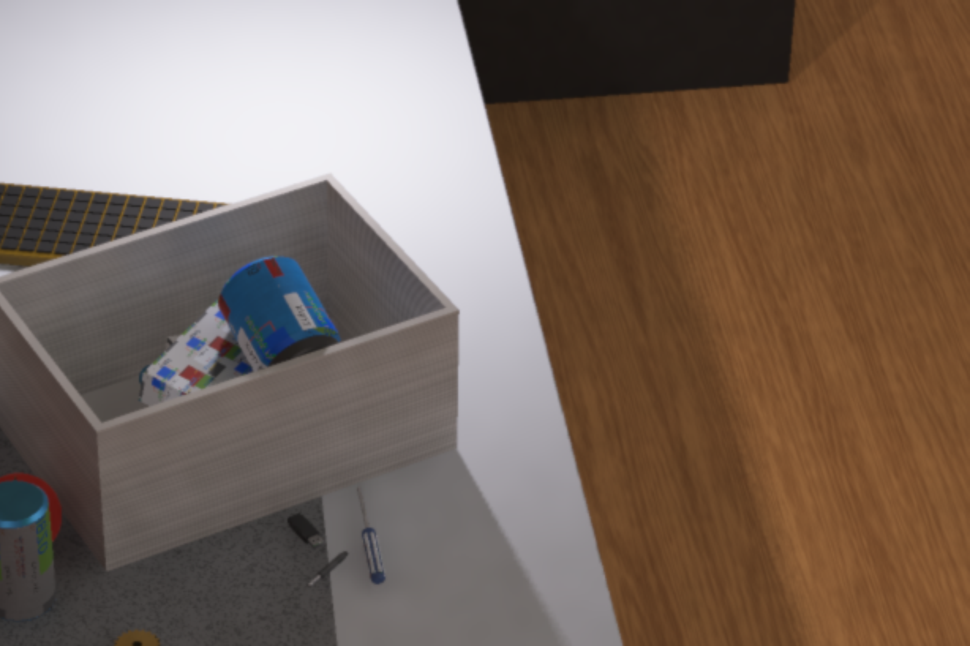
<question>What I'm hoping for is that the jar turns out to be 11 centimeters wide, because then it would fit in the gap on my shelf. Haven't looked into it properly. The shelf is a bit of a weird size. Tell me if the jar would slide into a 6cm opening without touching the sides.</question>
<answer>no</answer>
